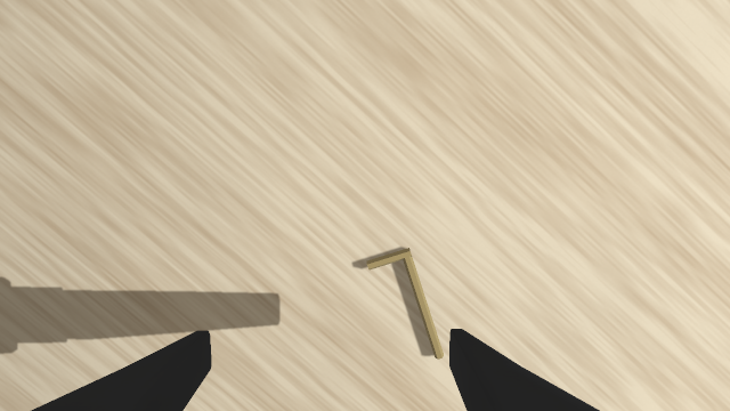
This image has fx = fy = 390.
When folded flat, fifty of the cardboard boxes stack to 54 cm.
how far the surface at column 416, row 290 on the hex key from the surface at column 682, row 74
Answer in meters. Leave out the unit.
0.121
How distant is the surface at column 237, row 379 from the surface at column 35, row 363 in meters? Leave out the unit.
0.084
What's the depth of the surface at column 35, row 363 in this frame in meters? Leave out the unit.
0.159
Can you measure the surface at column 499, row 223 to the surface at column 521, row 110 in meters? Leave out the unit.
0.042
